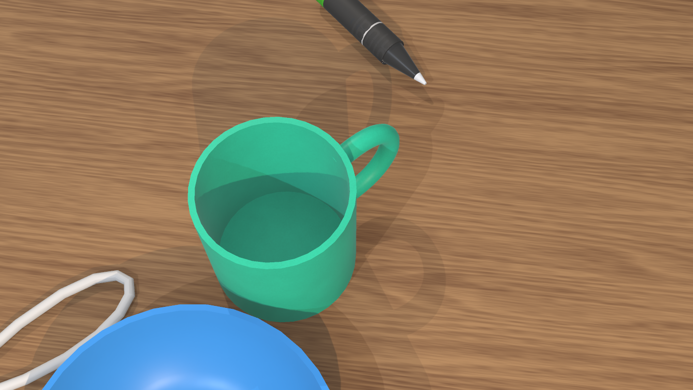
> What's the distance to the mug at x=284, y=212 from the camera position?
44cm from the camera.
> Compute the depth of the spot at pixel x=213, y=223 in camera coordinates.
I'd estimate 42cm.
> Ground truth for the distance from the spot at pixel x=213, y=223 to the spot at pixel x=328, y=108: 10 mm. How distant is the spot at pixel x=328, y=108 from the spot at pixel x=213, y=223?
About 10cm, going by the photo. Is 10 mm a typo?
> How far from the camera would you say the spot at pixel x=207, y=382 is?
Around 40cm.
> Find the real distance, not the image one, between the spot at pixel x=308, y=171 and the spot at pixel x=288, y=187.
3cm or so.
